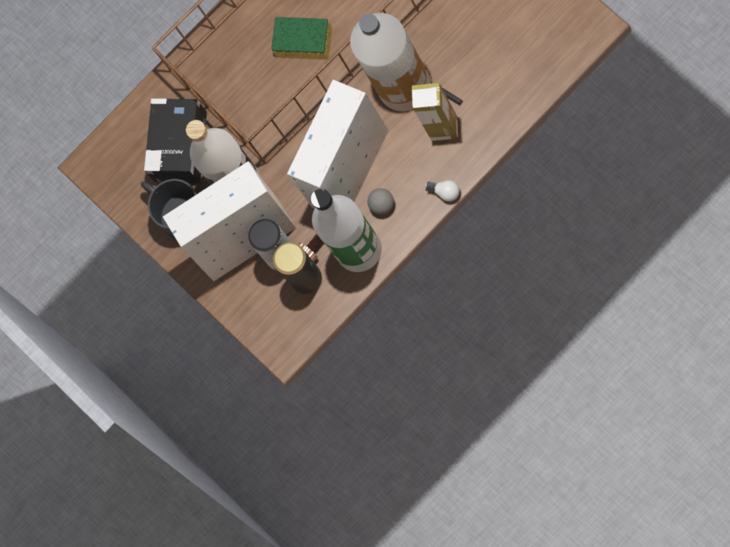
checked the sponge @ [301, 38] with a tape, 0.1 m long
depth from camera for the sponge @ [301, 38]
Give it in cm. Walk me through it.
Actual size ≈ 10.0 cm (given)
Endpoints: (273, 36), (330, 39)
Apparent size = √((330 - 273)² + (39 - 36)²) = 57 px
Focal length ≈ 3050 px
Depth = focal length · actual size / apparent size = 3050 · 10.0 / 57 = 535.1 cm
